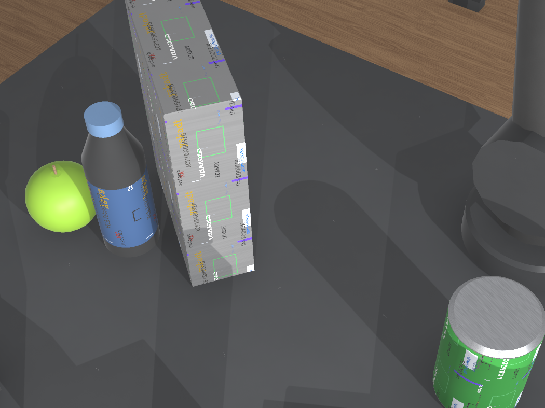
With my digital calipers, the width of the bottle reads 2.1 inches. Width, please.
It's 2.1 inches.
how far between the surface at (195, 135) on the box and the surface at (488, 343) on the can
10.8 inches
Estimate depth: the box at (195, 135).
26.2 inches from the camera.
